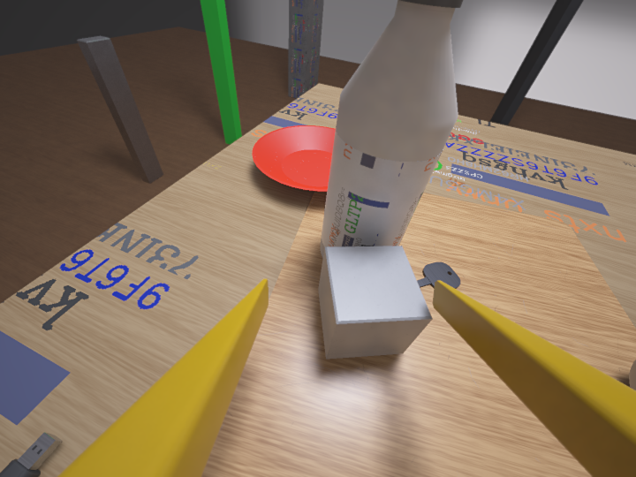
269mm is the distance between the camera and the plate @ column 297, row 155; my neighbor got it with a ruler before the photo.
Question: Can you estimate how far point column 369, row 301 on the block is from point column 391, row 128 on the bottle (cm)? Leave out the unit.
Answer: 7.1

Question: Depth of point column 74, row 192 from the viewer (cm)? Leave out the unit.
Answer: 117.8

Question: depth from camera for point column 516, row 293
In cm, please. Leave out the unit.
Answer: 17.6

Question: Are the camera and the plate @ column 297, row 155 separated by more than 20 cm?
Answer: Yes.

